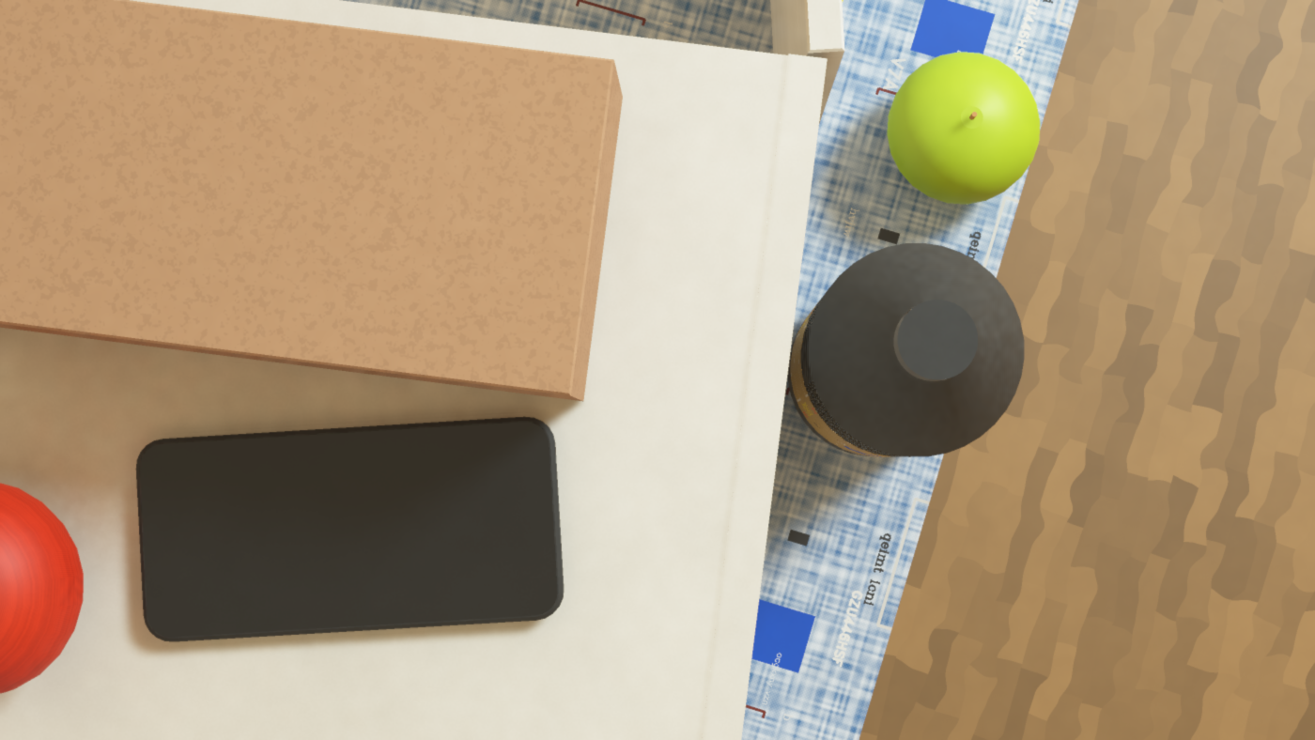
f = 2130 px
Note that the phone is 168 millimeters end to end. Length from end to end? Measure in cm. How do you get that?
Physical size ≈ 16.8 cm (your figure)
Answer: 16.8 cm
